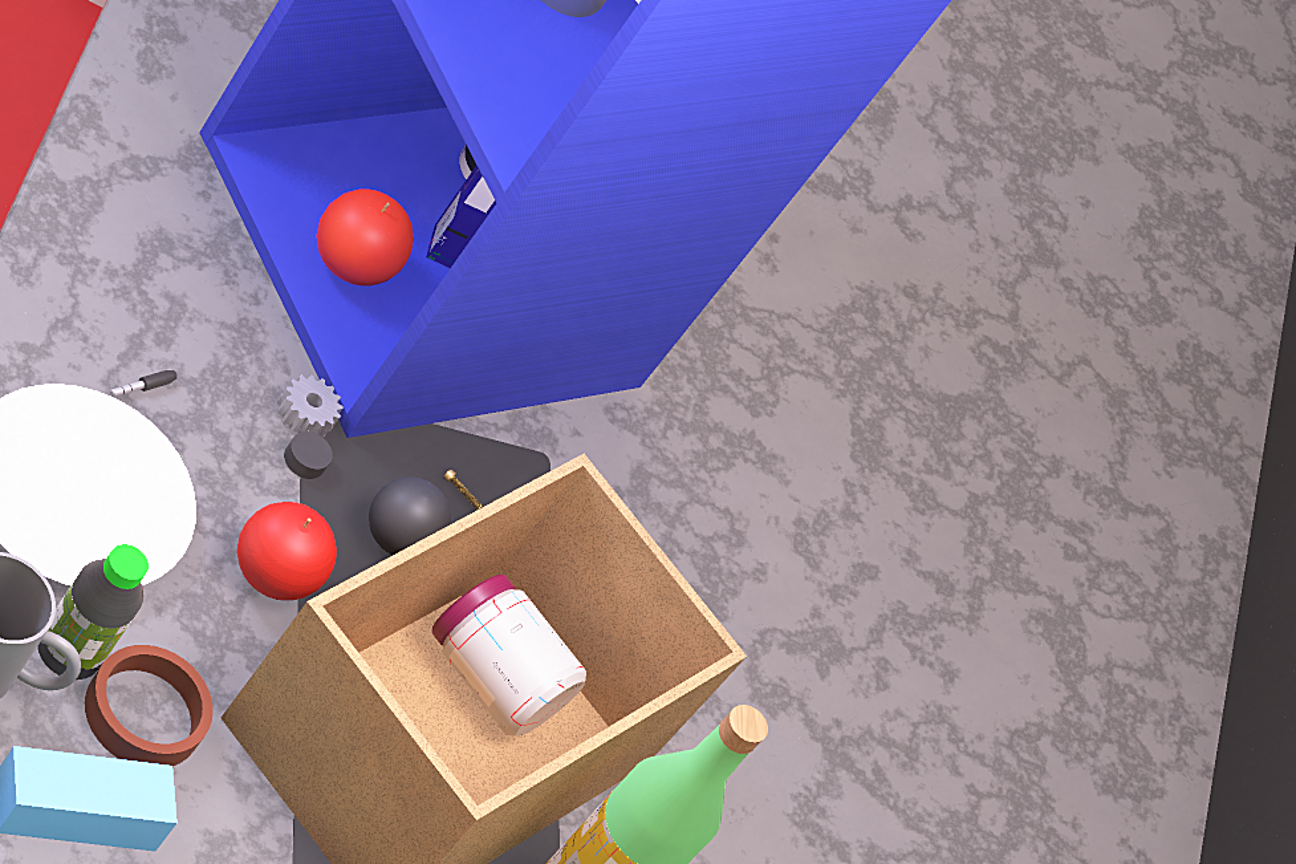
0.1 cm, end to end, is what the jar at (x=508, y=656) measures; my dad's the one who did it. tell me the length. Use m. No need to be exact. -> That 0.1 cm doesn't fit this picture. I'd estimate 0.1 metres.
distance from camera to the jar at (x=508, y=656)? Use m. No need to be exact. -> 3 metres
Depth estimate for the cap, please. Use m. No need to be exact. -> 3.1 metres
